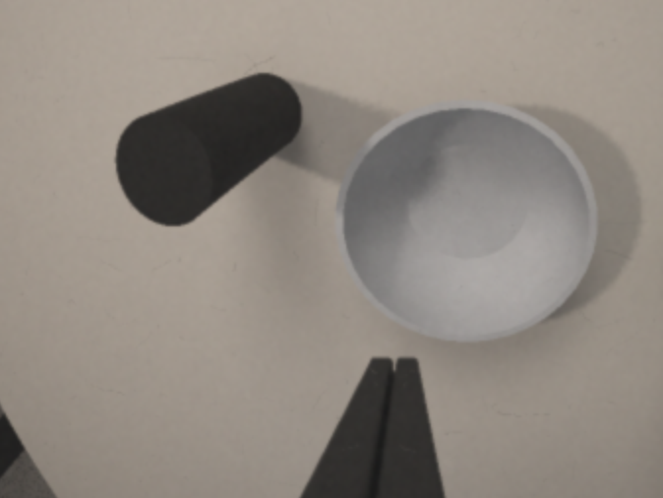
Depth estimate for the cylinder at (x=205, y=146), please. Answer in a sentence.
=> It's about 148 mm away.
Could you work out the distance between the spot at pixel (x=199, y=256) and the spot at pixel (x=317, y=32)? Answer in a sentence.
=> They're about 126 mm apart.
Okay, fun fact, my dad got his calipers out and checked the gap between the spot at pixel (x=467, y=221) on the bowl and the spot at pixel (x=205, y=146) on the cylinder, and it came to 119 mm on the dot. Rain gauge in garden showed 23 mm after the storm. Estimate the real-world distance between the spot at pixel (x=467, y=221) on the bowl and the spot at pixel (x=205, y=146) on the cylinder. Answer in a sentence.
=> It comes to 119 mm.
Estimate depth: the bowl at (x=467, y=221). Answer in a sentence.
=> The depth is 220 mm.
